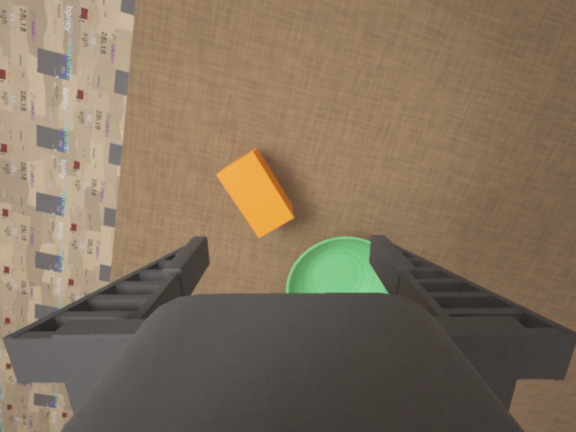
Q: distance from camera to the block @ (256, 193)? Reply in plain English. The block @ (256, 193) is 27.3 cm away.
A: Seen from the camera, the block @ (256, 193) lies at a depth of 27.3 cm.
